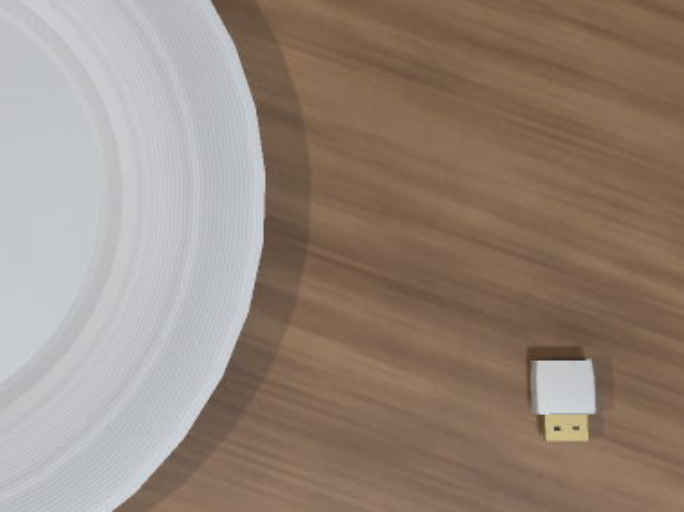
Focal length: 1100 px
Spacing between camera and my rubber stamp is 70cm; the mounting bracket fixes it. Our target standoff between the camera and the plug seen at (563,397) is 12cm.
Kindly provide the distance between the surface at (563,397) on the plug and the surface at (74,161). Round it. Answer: 18cm
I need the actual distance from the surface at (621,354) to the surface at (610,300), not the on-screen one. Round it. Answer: 2cm
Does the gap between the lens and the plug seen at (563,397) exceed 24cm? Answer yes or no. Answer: yes
